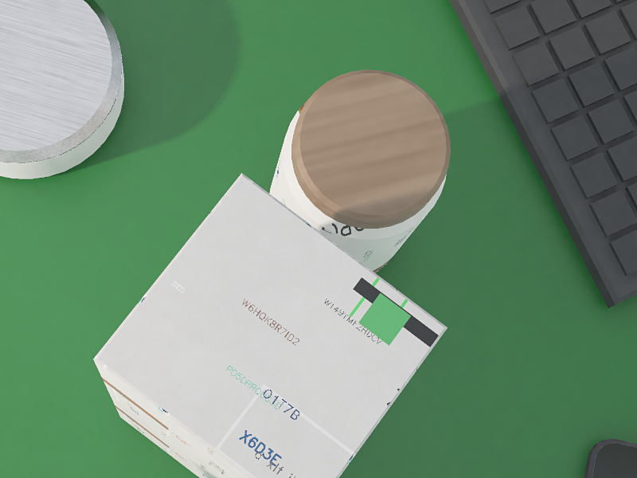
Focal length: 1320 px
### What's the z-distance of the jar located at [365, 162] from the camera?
47.4 cm

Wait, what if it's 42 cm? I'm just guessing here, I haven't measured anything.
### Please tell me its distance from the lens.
47.4 cm

